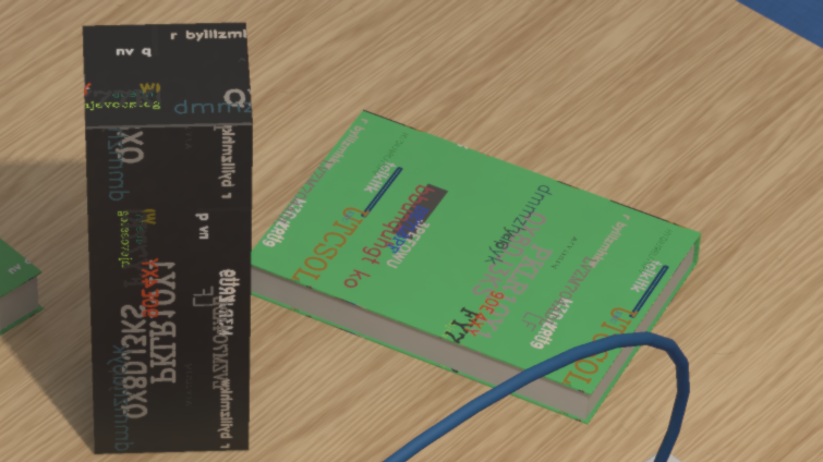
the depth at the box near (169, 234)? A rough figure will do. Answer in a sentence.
Relative to the camera, the box near (169, 234) sits at a depth of 1.8m.
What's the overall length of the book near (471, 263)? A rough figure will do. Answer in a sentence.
Along its longest axis, the book near (471, 263) measures 0.2m.
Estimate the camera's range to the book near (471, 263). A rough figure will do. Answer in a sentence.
The range from the camera to the book near (471, 263) is 1.9m.
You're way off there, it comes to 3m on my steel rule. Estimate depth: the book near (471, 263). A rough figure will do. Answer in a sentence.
The depth of the book near (471, 263) is 3m.
